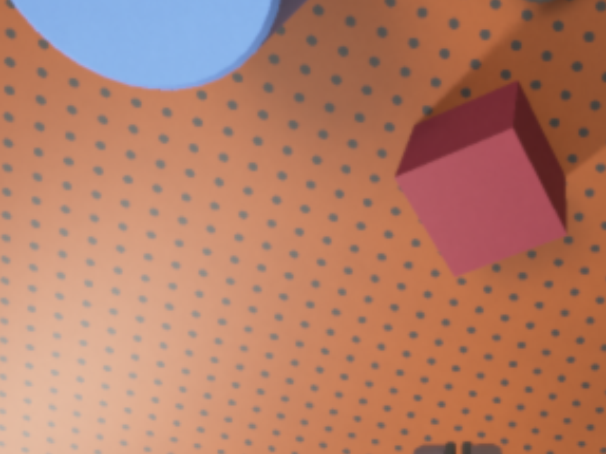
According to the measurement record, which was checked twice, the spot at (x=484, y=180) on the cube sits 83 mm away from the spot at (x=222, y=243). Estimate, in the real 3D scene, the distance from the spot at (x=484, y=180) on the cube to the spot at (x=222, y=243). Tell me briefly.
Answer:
According to the information above, 83 mm.
